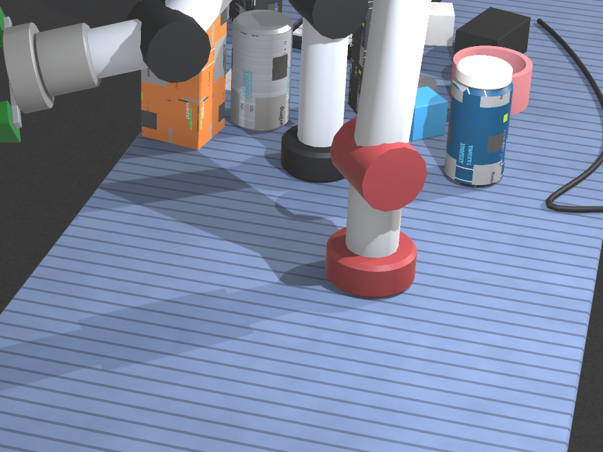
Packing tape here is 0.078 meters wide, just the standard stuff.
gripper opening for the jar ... 0.06 meters
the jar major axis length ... 0.14 meters
